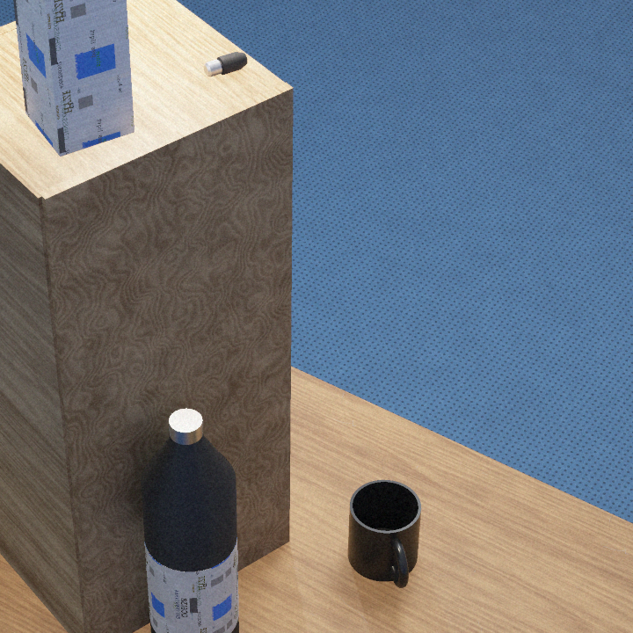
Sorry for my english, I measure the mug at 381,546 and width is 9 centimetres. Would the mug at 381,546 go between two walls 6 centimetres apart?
No
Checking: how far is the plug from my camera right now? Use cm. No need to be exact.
Approx. 206 centimetres
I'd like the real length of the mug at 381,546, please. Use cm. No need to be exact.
Approx. 13 centimetres
